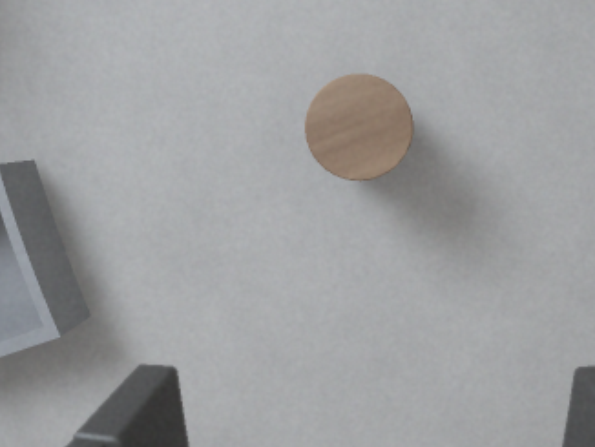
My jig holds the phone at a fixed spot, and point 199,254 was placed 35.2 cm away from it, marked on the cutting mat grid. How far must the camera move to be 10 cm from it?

Going by the figure you gave, it's 25.2 cm.

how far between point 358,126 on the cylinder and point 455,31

It comes to 10.8 cm.

